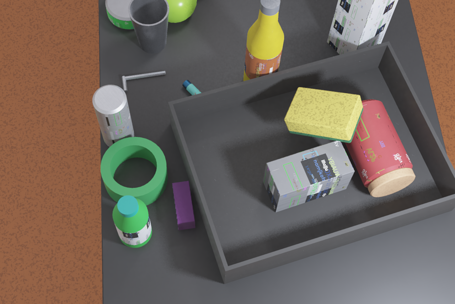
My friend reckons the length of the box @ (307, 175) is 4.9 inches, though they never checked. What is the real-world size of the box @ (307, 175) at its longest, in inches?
5.6 inches
